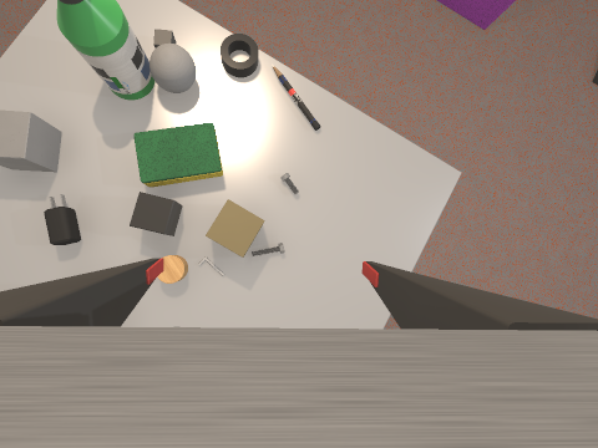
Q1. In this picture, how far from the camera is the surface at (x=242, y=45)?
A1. 387 millimeters

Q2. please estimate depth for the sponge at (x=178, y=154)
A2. 339 millimeters

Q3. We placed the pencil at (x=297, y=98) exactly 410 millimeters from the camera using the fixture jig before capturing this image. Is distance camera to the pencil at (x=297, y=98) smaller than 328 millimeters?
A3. nope

